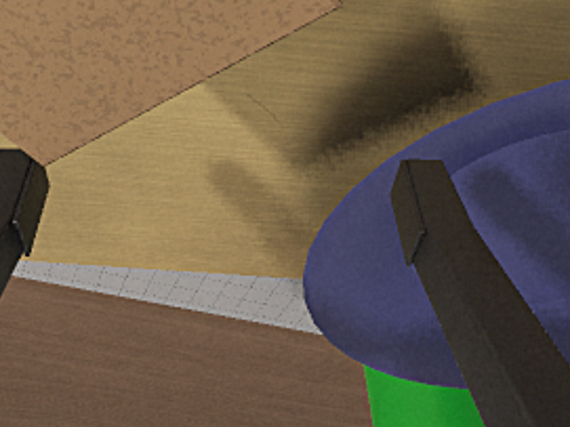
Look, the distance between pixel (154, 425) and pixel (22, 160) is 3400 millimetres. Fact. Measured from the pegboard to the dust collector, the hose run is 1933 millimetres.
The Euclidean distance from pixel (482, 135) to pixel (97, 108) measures 154 millimetres.
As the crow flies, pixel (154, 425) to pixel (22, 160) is 3400 millimetres.
